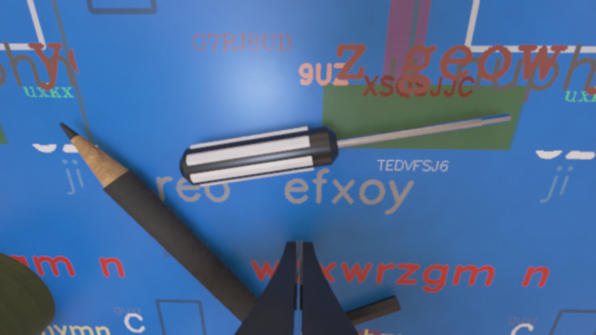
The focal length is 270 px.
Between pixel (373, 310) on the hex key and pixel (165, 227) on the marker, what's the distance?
Roughly 0.106 m.
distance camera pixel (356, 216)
Roughly 0.122 m.
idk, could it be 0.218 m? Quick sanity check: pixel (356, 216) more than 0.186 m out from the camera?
No.
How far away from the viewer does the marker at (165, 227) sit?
Roughly 0.113 m.
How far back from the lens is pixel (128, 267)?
Roughly 0.135 m.
